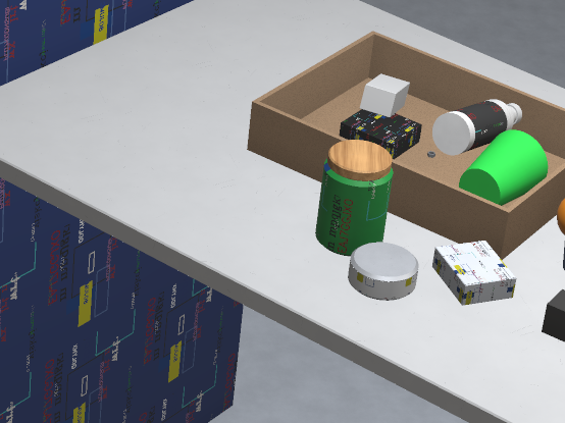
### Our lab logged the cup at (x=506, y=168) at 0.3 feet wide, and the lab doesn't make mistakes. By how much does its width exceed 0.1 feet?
0.2 feet

